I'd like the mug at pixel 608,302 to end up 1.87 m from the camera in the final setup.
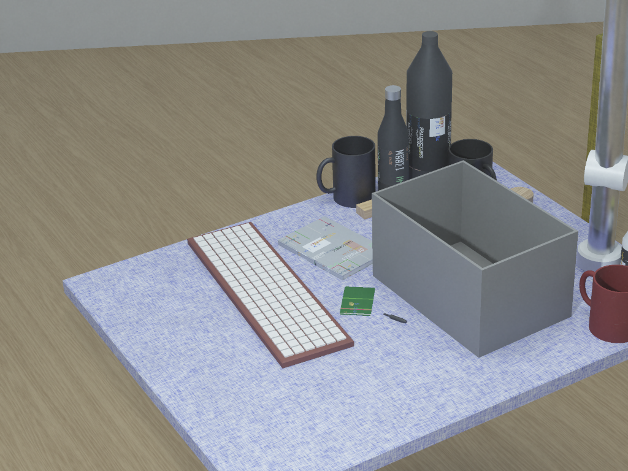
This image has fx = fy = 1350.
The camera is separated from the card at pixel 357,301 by 2.35 m.
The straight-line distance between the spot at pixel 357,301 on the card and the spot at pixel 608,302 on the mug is 0.43 m.
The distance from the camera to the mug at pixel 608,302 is 2.19 m.
